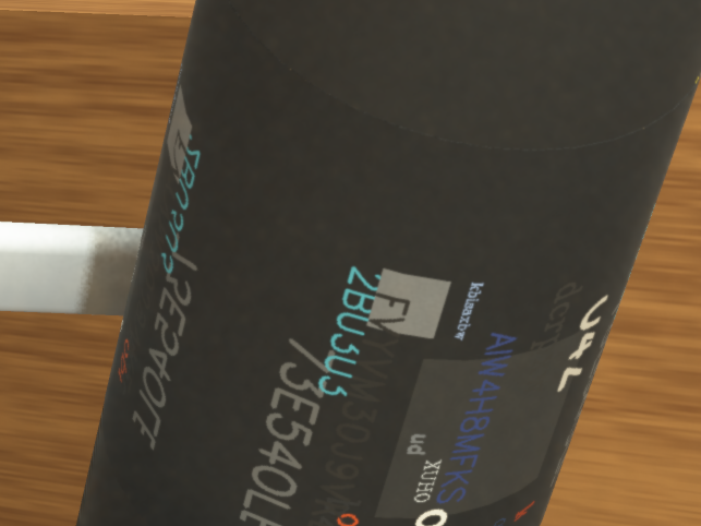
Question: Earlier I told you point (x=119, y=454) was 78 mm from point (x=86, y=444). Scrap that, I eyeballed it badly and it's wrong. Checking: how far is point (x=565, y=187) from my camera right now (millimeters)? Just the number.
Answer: 574

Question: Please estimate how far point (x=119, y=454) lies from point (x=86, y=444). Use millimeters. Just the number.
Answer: 415

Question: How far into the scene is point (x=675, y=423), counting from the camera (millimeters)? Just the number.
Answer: 922

